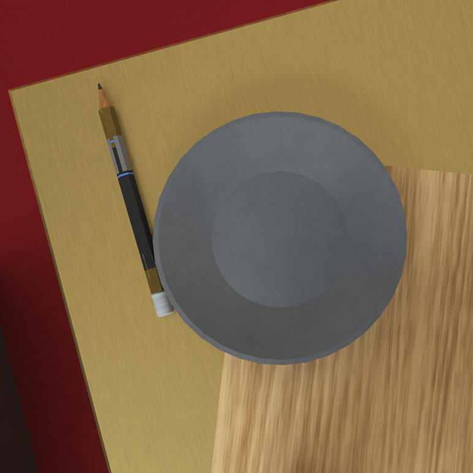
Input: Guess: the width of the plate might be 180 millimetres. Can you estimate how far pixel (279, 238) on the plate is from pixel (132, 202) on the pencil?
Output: 89 millimetres
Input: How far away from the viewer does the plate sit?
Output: 481 millimetres
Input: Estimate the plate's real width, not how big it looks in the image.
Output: 144 millimetres
